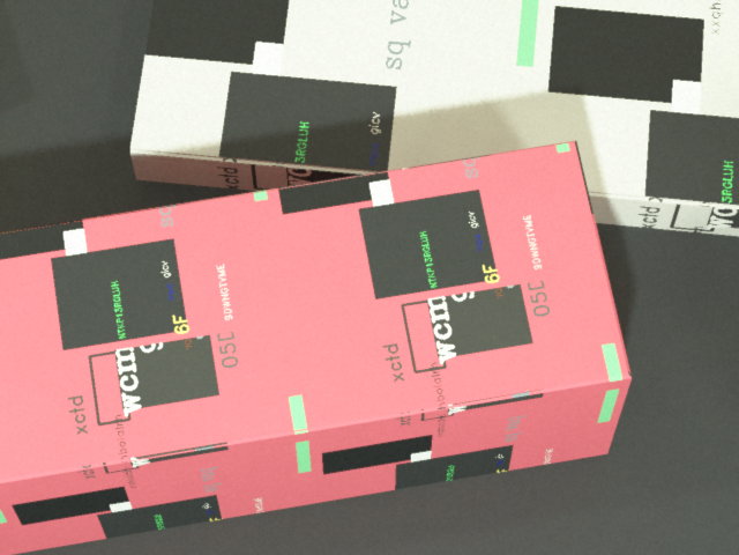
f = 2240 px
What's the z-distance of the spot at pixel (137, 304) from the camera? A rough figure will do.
0.62 metres
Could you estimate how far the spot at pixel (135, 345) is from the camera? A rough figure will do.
0.62 metres
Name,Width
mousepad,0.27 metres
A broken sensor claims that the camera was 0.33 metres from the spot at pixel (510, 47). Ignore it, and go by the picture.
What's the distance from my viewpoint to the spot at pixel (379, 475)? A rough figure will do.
0.66 metres
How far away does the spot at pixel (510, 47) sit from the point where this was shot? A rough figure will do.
0.71 metres
